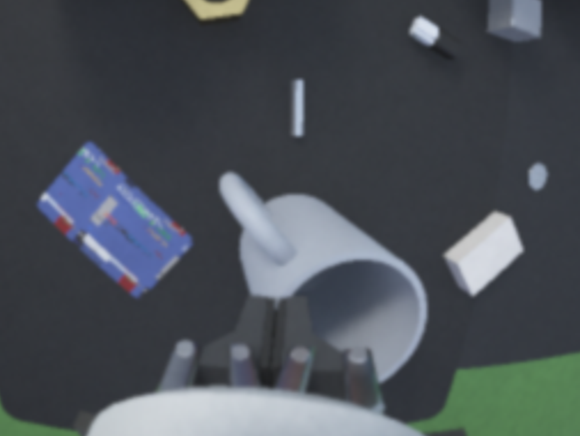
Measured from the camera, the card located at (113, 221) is 0.23m away.
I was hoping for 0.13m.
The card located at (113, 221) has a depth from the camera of 0.23m.
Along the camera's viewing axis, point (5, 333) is 0.233m out.
